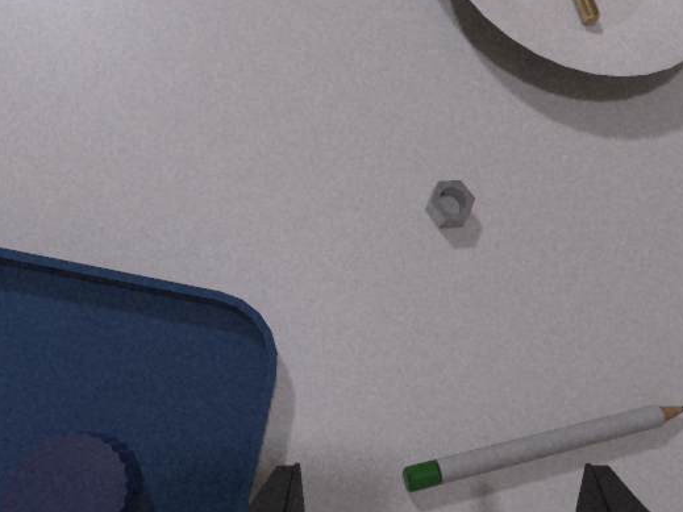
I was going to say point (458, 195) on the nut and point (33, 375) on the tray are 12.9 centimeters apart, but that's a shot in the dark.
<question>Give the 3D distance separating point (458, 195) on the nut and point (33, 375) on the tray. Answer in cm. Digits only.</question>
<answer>15.9</answer>
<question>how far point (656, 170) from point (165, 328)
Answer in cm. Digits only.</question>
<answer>21.3</answer>
